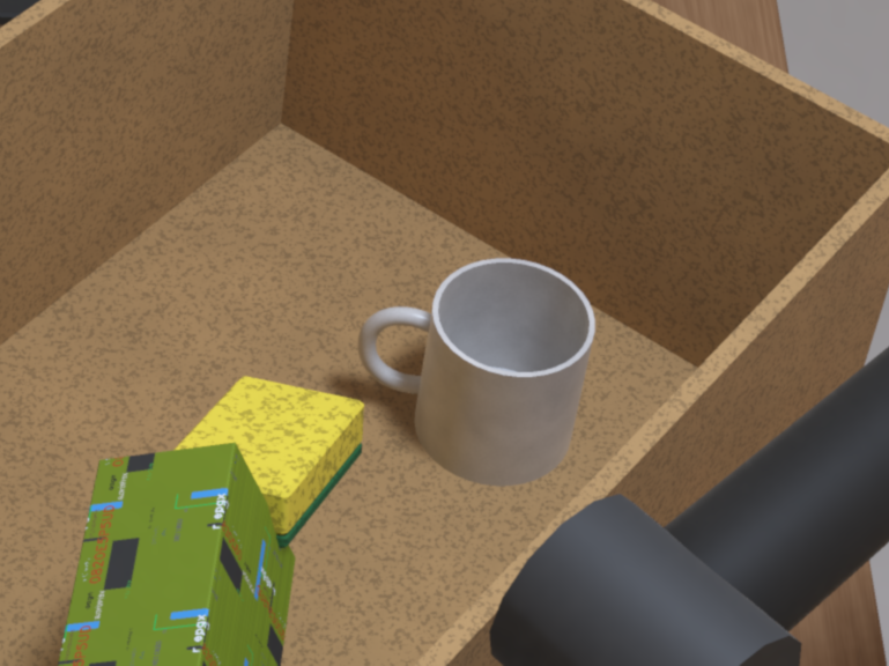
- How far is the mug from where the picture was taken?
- Roughly 148 centimeters
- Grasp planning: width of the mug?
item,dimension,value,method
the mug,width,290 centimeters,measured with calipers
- It looks closer to 11 centimeters, so I'd double-check that 290 centimeters.
